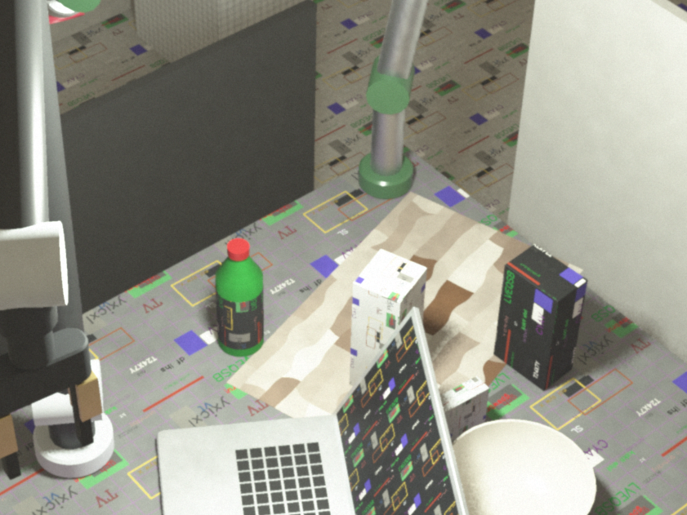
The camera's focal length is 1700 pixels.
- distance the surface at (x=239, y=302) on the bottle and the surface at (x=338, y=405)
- Approximately 0.19 m.
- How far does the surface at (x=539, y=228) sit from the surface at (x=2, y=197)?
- About 1.59 m apart.
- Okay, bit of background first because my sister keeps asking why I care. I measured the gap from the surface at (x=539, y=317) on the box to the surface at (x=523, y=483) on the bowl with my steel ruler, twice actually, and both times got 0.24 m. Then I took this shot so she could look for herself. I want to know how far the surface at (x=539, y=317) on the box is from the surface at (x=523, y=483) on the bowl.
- It's 0.24 m, as stated.
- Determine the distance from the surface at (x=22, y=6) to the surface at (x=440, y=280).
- It comes to 1.06 m.
